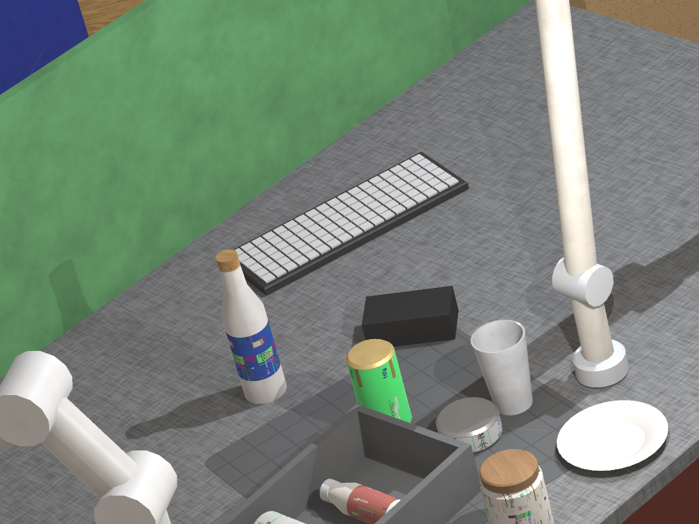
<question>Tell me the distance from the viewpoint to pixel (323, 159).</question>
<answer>Approximately 15.9 feet.</answer>
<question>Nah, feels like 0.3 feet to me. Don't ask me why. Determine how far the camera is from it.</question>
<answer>It's roughly 15.9 feet from the lens.</answer>
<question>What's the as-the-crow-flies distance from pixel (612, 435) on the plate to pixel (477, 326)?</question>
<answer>I get 1.2 feet.</answer>
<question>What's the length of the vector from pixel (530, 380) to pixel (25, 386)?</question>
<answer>About 2.4 feet apart.</answer>
